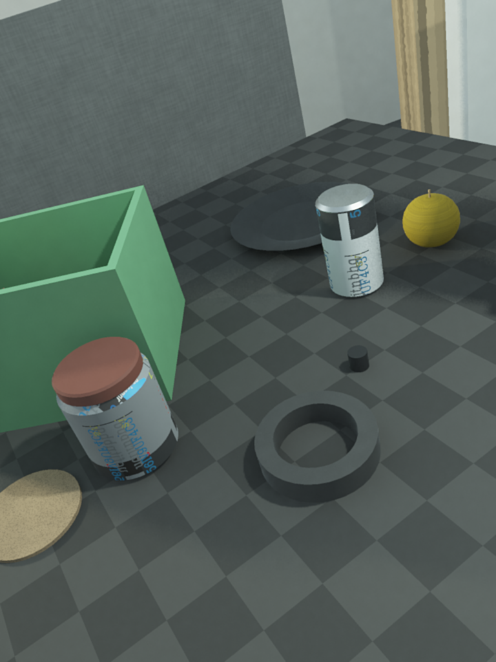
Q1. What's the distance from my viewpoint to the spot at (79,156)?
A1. Approximately 1.154 metres.

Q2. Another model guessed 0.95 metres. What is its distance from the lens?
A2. Roughly 1.154 metres from the viewpoint.

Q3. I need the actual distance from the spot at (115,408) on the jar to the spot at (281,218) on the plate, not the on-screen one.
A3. Close to 0.512 metres.

